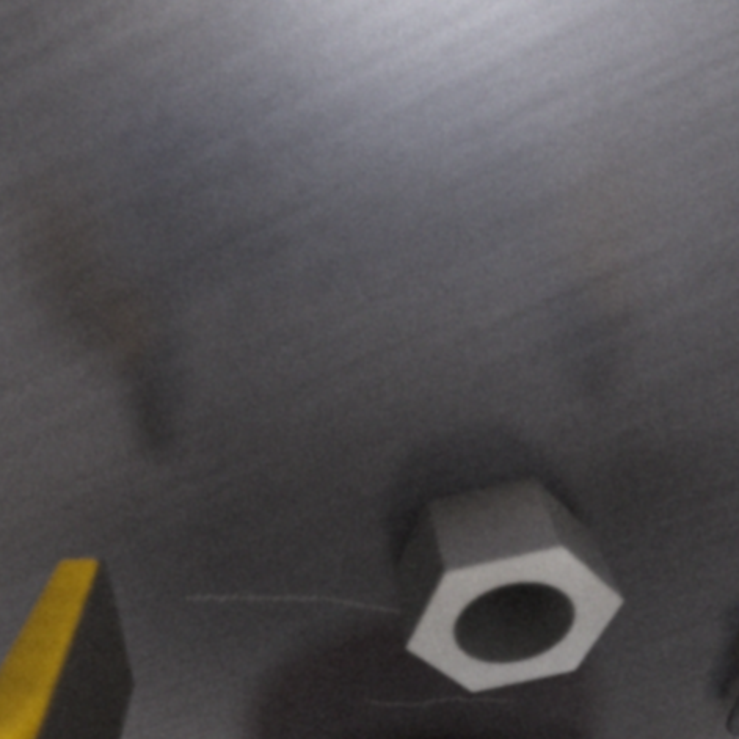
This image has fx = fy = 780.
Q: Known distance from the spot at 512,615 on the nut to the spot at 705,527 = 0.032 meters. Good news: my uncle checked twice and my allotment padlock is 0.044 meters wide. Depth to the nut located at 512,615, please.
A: The camera is 0.116 meters from the nut located at 512,615.
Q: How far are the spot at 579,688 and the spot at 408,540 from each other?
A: I get 0.05 meters.
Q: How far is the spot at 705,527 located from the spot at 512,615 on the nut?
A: Straight line: 0.032 meters.
